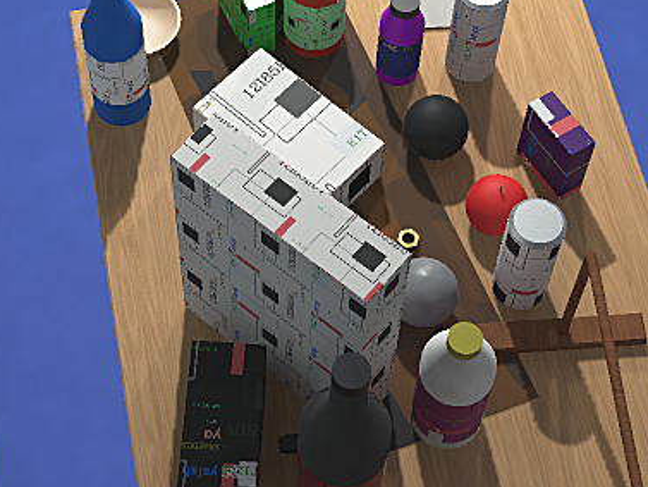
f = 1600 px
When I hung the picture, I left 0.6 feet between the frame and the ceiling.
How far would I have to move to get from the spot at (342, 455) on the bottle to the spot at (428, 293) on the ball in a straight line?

0.9 feet

